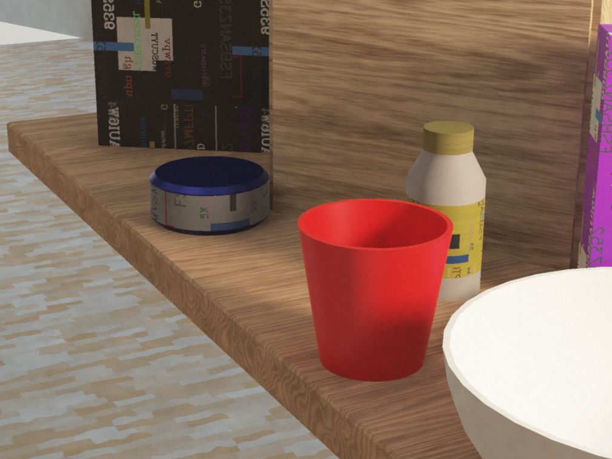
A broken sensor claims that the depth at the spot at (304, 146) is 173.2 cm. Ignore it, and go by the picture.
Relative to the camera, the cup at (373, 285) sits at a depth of 61.7 cm.
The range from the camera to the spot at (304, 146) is 87.2 cm.
